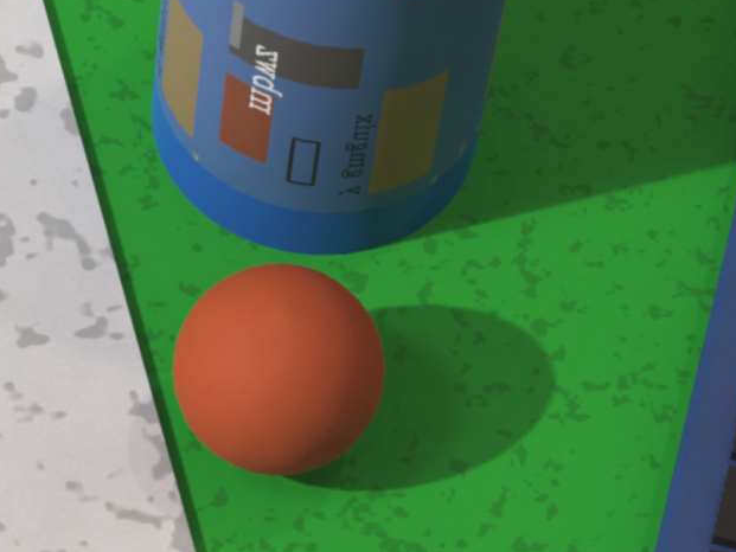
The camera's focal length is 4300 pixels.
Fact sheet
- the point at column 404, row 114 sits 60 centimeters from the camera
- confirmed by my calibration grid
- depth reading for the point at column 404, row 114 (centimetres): 60
